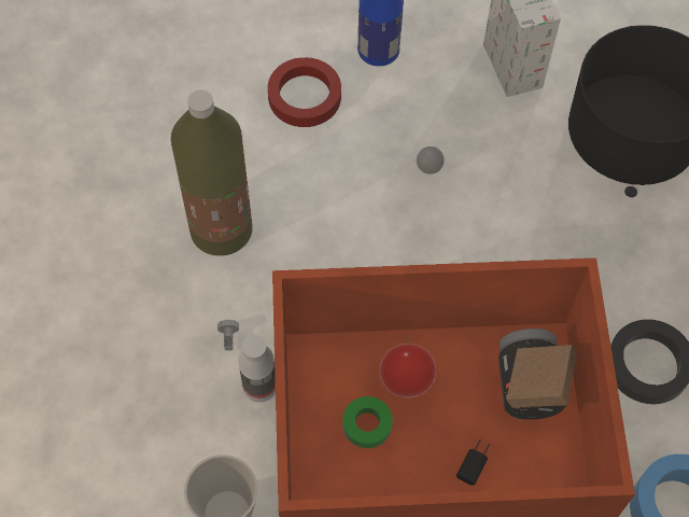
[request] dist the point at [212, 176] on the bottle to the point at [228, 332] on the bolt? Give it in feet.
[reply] 0.7
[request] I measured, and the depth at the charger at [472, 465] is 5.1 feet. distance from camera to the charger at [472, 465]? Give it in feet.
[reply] 5.1
